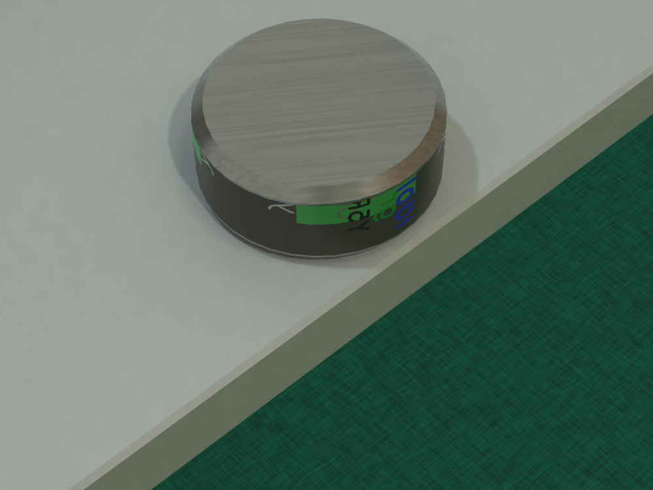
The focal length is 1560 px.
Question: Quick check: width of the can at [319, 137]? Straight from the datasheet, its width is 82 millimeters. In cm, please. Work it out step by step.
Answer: True size = 8.2 cm (as stated)
No estimate is needed, so the answer is 8.2 cm.
